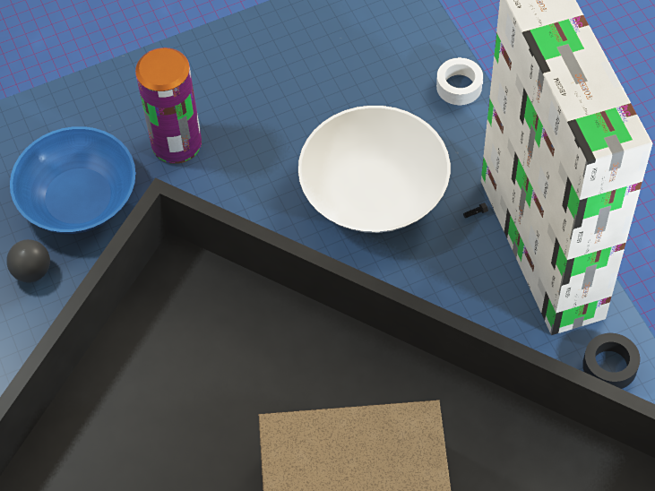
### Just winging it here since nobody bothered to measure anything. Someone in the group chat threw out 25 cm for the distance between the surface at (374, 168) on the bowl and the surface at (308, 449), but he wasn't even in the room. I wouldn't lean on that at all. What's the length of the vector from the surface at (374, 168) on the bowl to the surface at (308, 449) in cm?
37

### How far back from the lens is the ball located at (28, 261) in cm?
151

